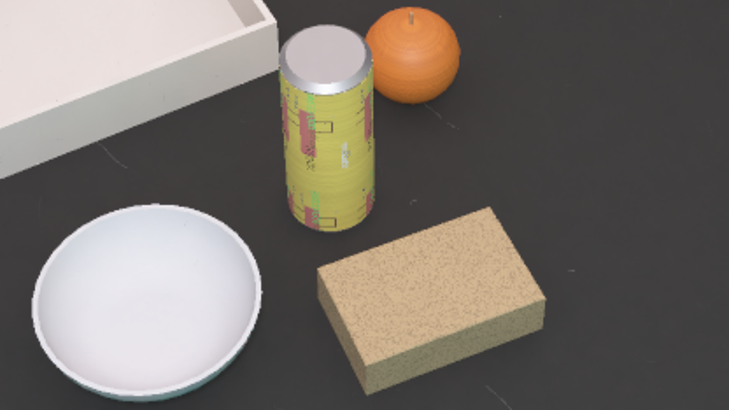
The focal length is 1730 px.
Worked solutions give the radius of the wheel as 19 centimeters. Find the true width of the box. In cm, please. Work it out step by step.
Distance from the camera: about 98.8 cm
Endpoints: (408, 237), (455, 360)
Size in pixels = sqrt((455 - 408)^2 + (360 - 237)^2) = 132 px
Actual size = distance from the camera * size in pixels / focal length = 98.8 * 132 / 1730 = 7.5 cm
